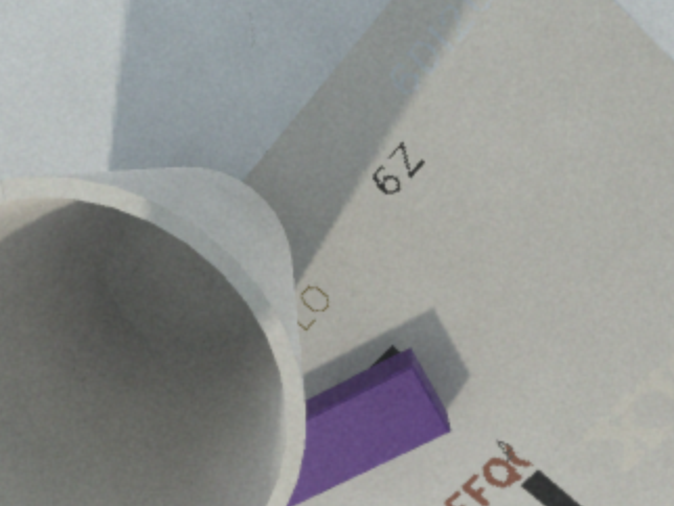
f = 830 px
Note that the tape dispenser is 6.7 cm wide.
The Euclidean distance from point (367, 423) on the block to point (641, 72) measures 11.1 cm.
